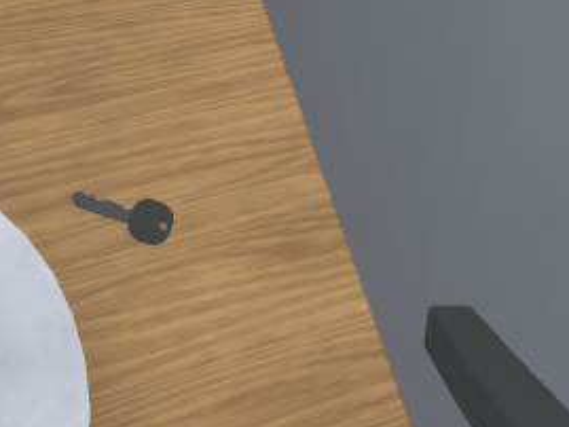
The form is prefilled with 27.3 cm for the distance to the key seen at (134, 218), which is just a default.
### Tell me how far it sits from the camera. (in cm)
~27.6 cm

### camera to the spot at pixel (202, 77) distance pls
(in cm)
~30.1 cm

